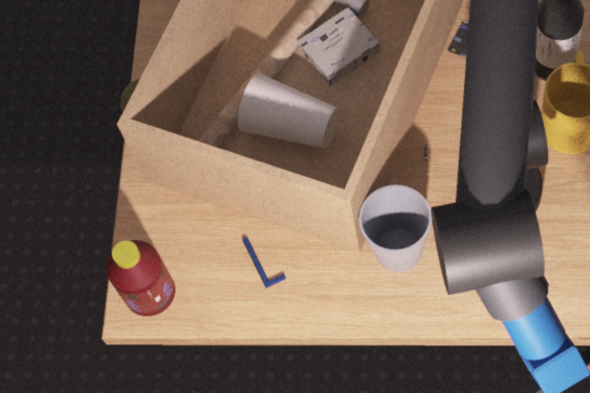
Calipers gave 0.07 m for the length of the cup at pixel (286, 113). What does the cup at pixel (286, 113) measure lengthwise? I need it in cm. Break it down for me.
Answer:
Actual size = 7.0 cm (your figure)
So the length is 7.0 cm.
